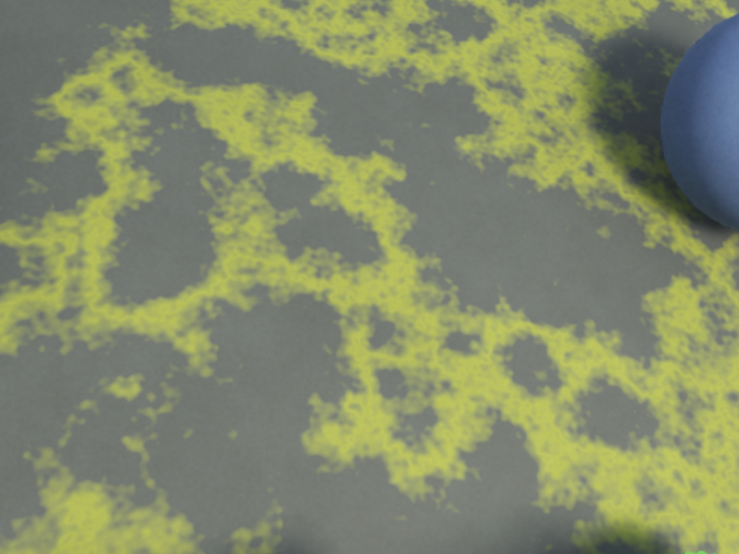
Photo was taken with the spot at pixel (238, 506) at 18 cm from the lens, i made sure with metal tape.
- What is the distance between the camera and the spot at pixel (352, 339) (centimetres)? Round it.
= 20
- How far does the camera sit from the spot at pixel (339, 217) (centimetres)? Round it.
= 22
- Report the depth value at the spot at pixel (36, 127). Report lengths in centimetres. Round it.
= 22
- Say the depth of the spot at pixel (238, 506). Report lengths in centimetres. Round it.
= 18
